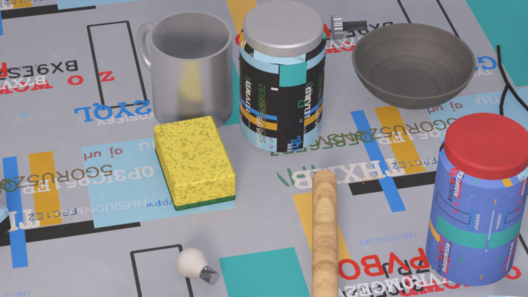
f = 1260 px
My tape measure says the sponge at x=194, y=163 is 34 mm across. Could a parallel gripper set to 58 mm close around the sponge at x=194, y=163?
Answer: yes
